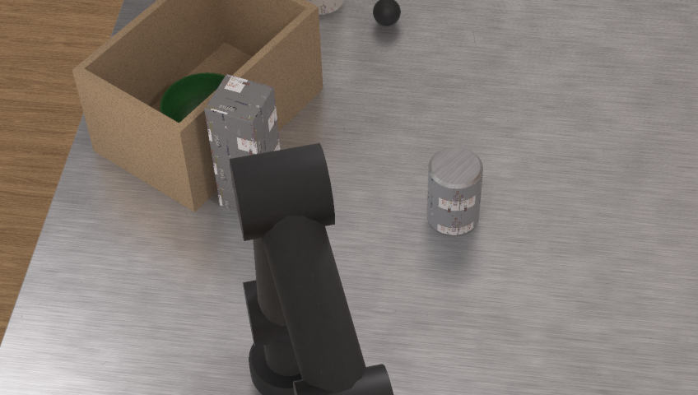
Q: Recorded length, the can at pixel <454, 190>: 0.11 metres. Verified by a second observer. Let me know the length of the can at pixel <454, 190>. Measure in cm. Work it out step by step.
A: Actual span = 11.0 cm (your figure)
So the length is 11.0 cm.
